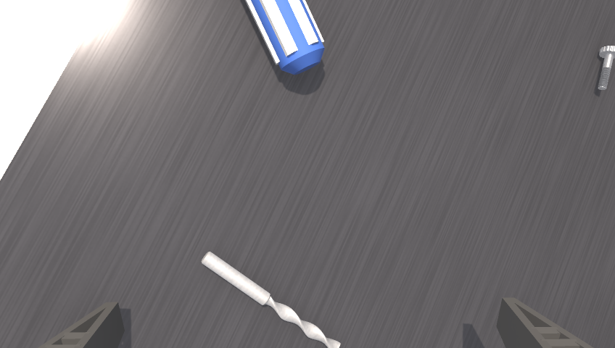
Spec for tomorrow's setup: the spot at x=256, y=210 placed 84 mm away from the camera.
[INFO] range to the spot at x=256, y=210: 138 mm
